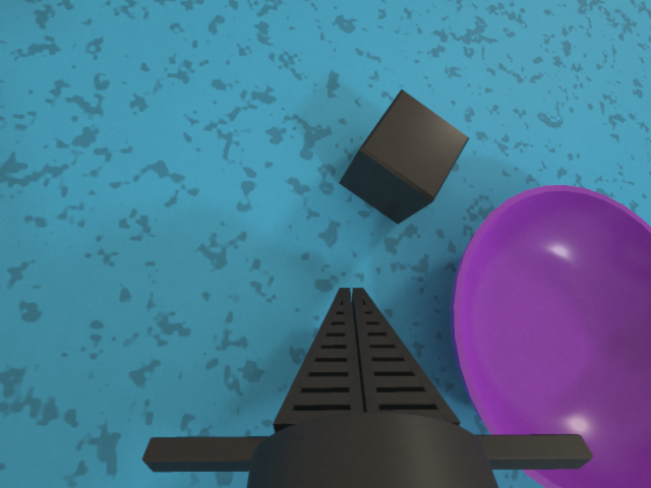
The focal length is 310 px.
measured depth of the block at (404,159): 12.7 cm
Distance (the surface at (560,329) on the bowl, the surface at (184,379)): 18.5 cm
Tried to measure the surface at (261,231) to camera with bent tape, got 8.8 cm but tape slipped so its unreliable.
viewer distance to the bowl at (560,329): 16.3 cm
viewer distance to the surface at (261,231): 14.7 cm
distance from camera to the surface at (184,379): 12.8 cm
